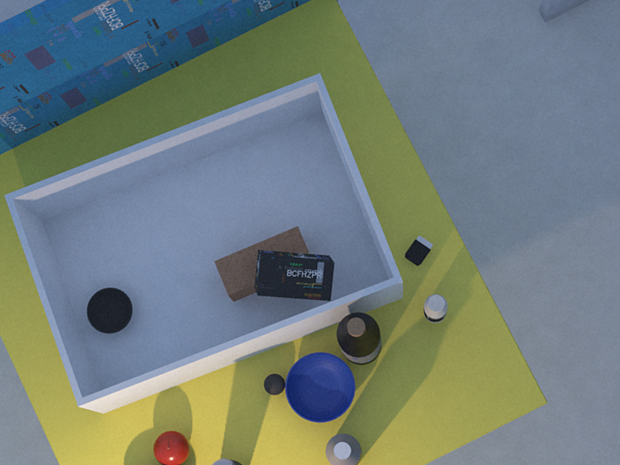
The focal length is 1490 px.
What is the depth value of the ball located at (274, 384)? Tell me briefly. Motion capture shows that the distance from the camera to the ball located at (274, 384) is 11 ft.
Depth: 11 ft.
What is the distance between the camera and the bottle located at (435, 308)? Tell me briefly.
The camera is 11 ft from the bottle located at (435, 308).
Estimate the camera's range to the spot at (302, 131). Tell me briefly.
The camera is 11 ft from the spot at (302, 131).
